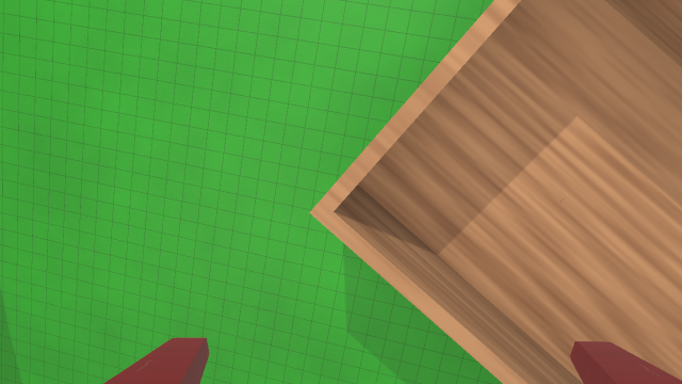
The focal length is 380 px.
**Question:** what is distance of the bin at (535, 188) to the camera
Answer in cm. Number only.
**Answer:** 20

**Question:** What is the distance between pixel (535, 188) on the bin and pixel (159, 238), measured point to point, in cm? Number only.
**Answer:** 22

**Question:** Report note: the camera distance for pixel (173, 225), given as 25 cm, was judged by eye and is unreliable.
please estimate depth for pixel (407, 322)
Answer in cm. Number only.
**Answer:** 22

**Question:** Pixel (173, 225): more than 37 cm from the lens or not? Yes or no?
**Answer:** No

